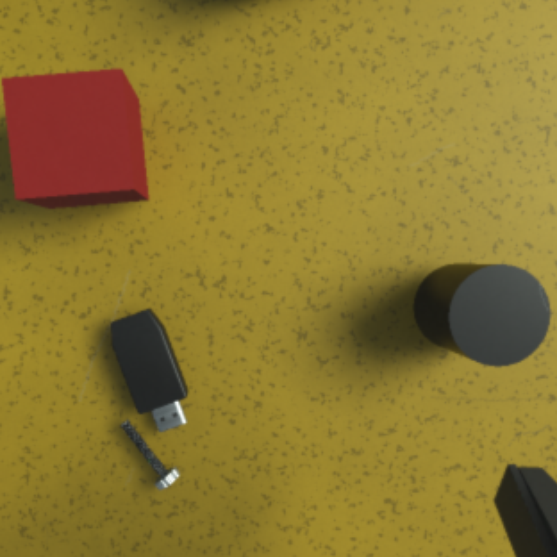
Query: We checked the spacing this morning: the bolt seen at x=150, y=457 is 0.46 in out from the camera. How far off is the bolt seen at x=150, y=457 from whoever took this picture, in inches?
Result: I think there's been a mix-up: it looks like 6.6 in, not 0.46 in.
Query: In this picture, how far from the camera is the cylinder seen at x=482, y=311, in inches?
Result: 5.9 in
